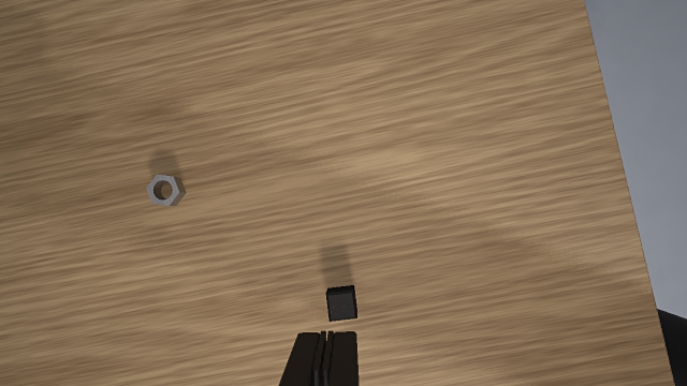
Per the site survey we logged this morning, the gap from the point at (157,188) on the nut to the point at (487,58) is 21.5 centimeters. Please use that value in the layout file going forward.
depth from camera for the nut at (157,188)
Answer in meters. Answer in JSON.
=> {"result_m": 0.237}
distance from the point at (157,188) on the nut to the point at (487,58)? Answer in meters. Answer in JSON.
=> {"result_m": 0.215}
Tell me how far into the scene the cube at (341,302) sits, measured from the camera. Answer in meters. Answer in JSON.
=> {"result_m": 0.219}
